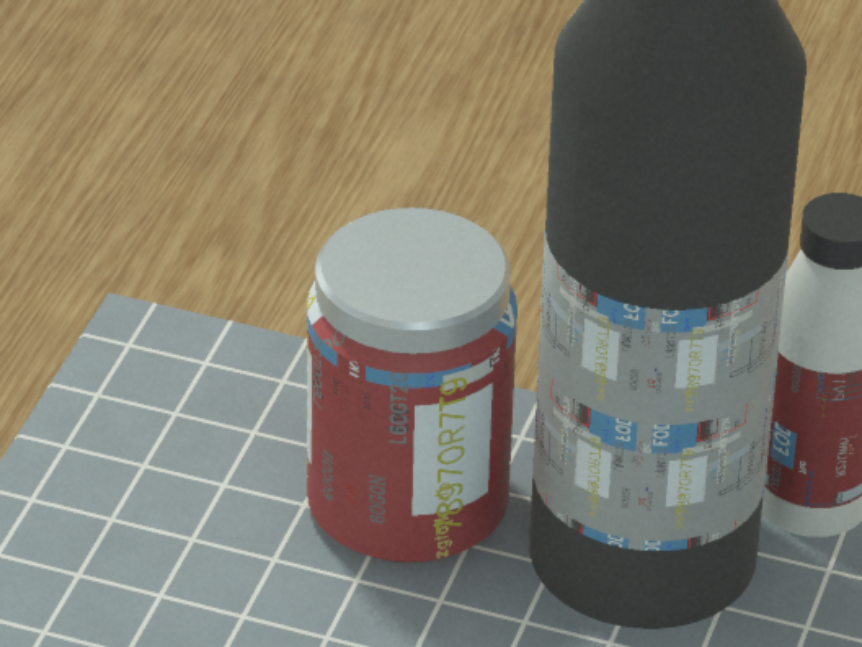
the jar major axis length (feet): 0.4
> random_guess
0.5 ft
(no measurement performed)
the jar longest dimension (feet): 0.4
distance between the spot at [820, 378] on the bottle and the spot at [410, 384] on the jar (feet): 0.5
